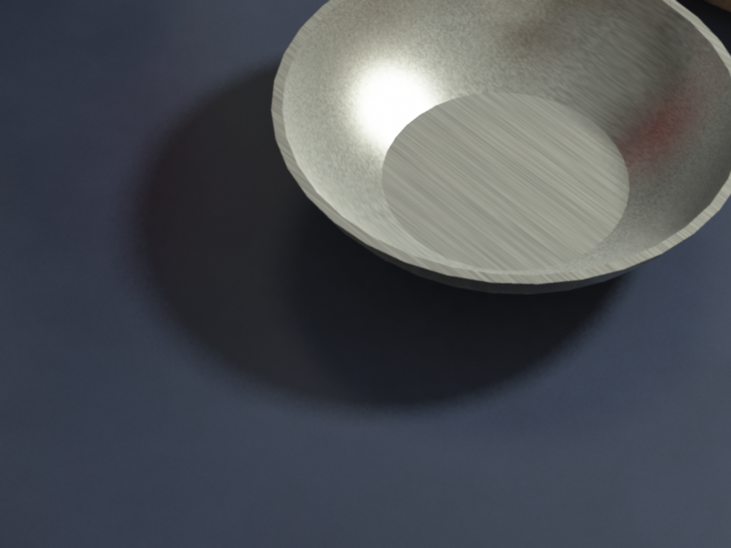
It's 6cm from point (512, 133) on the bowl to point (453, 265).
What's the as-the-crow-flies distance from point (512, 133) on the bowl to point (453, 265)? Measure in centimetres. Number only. 6
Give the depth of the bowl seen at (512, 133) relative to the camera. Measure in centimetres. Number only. 59
